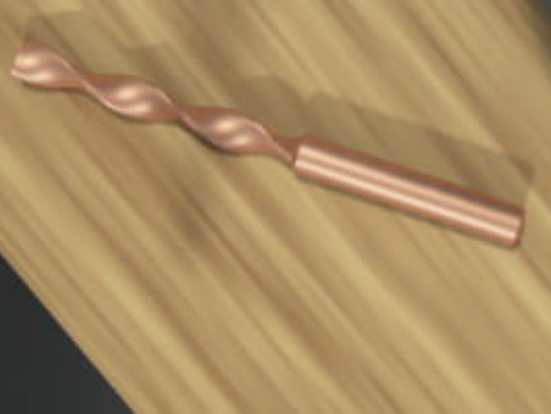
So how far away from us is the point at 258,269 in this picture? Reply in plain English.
That's 7.8 inches.

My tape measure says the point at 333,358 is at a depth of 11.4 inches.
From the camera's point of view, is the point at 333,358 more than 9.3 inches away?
Yes.

